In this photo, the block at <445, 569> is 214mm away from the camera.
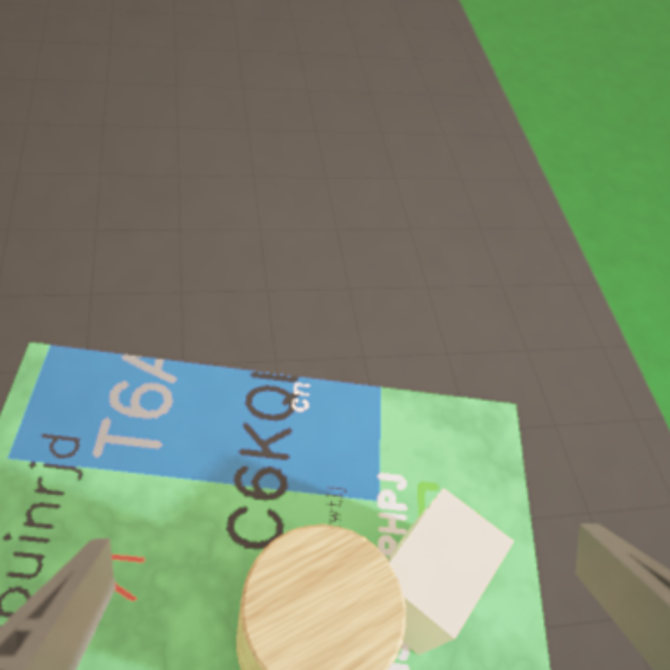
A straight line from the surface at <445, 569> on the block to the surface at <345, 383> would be 117mm long.
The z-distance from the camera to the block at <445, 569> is 214mm.
